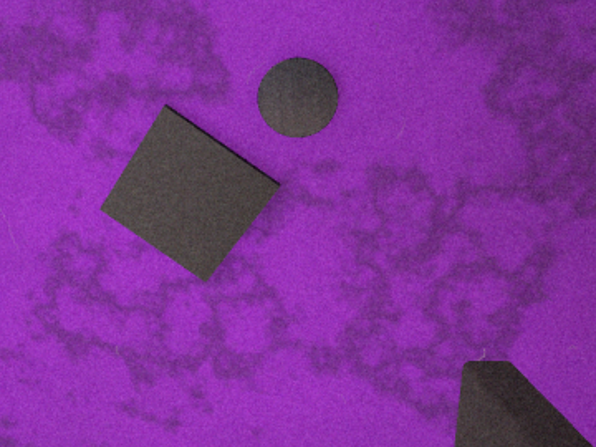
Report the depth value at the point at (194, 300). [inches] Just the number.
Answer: 8.5
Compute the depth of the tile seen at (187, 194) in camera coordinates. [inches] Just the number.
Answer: 7.7
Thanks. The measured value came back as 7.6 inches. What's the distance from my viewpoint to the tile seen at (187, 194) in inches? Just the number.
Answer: 7.6
